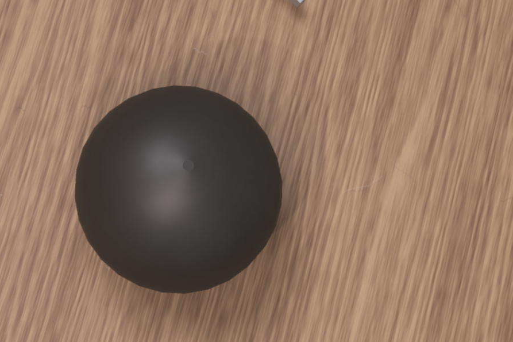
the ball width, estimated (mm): 65
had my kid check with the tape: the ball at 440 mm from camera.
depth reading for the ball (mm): 440
